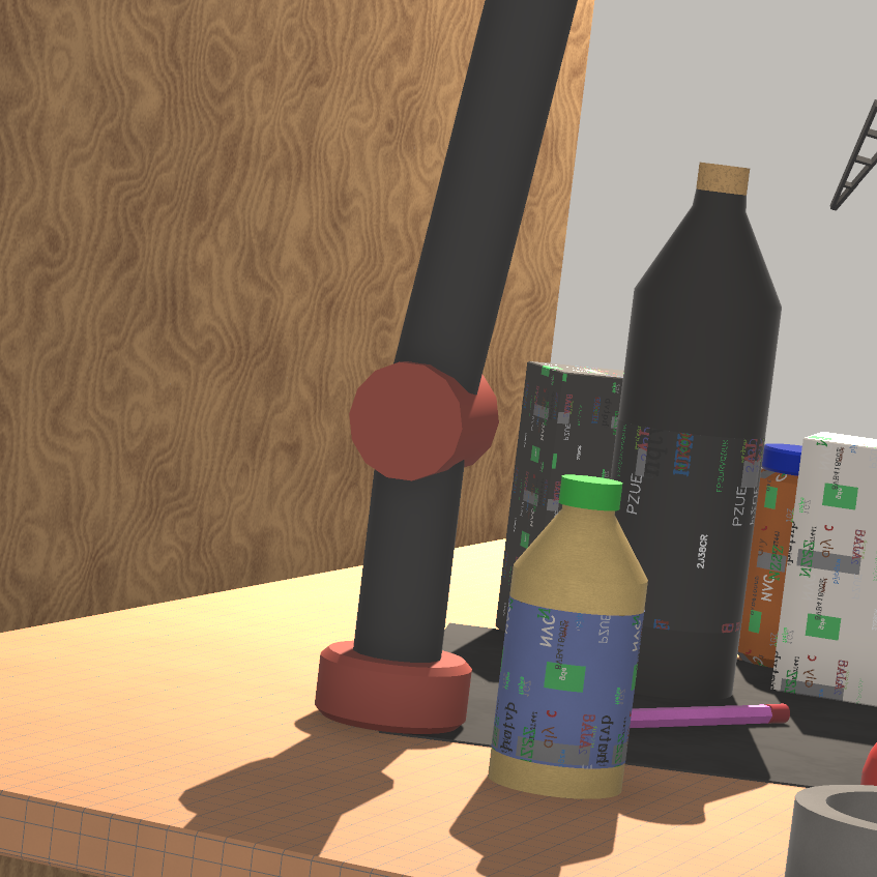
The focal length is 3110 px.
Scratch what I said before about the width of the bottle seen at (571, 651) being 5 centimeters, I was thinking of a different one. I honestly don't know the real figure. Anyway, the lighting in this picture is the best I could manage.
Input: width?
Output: About 7 centimeters
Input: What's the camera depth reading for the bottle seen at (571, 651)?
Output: About 150 centimeters
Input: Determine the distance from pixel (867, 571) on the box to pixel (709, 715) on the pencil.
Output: About 18 centimeters
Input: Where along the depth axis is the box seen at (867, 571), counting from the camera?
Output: About 187 centimeters
